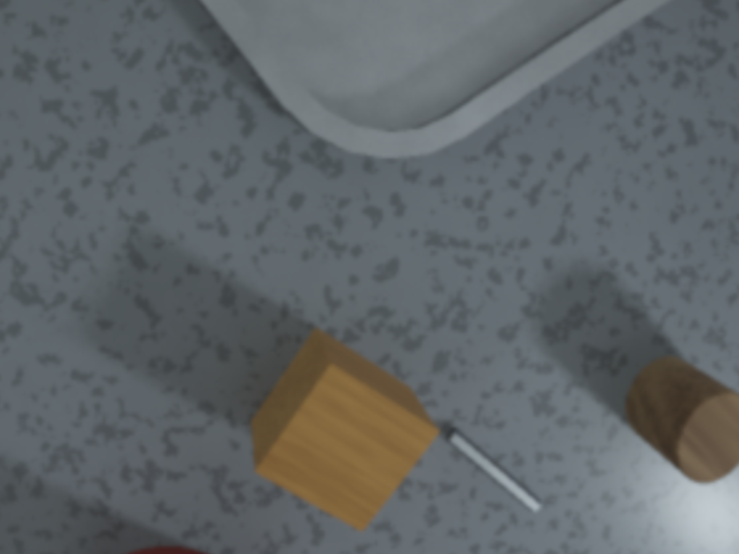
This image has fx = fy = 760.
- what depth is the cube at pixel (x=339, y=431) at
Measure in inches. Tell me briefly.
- 7.5 inches or so.
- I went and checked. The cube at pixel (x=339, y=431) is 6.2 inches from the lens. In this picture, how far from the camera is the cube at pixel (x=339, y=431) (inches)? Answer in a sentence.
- That's 6.2 inches.
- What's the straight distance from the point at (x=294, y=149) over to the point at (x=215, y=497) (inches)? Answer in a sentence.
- It comes to 3.6 inches.
